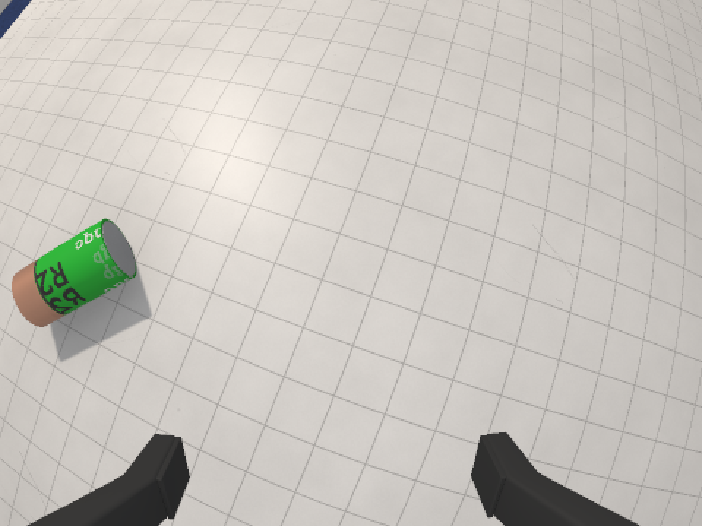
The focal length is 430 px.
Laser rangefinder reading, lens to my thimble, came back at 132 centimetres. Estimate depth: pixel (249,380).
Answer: 18.5 centimetres
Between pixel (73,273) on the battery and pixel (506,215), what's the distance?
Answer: 21.1 centimetres
